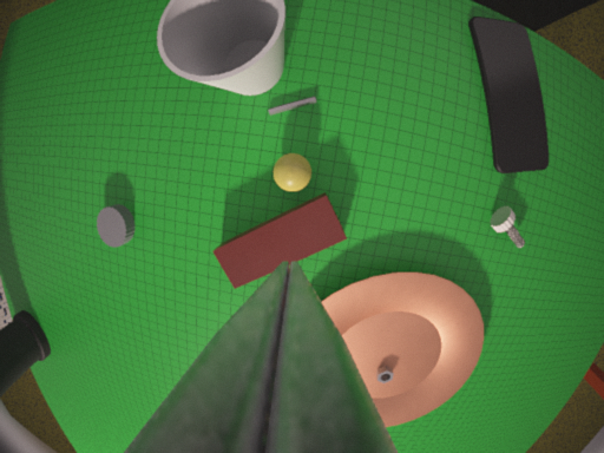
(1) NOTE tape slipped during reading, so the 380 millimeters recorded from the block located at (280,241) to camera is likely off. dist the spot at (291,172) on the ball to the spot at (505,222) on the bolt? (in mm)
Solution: 183 millimeters.
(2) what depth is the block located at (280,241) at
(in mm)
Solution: 216 millimeters.
